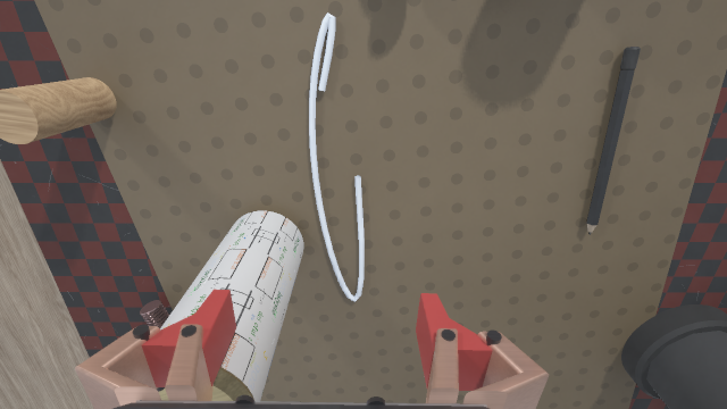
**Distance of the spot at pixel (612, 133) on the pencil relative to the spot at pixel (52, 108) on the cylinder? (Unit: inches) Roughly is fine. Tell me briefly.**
About 12 inches apart.

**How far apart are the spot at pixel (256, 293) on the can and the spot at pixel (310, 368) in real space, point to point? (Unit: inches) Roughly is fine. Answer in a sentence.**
The distance is about 7 inches.

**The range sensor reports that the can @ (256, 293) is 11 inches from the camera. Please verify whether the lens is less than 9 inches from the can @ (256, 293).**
no

